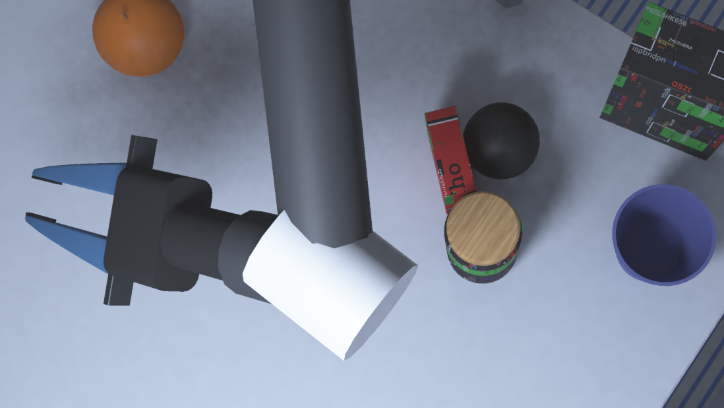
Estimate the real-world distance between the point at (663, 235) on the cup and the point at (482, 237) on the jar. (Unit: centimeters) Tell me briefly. I'd say 19.9 cm.
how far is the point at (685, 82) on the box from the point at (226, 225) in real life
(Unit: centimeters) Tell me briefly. The distance is about 37.3 cm.
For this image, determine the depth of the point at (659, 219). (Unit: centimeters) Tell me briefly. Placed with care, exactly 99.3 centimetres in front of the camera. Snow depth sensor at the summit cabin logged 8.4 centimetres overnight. You said it's 99.3 cm.
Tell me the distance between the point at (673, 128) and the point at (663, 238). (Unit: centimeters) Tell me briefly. It comes to 10 cm.
